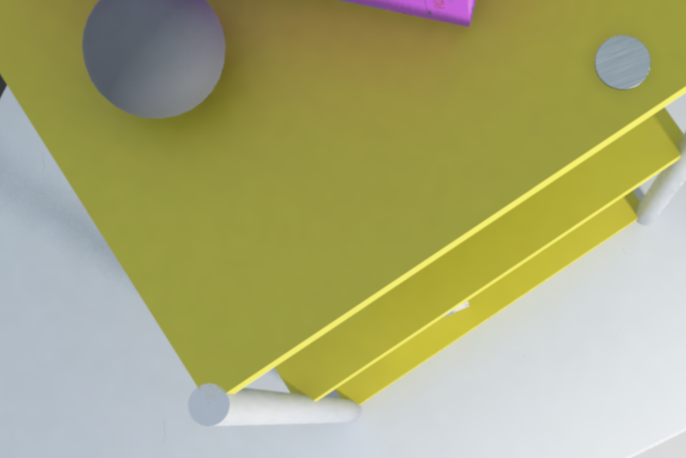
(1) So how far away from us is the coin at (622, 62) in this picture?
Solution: 54.3 centimeters.
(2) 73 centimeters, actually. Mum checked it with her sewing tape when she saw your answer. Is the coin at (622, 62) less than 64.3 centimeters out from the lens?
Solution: Nope.
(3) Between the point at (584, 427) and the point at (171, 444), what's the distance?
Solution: 44.5 centimeters.
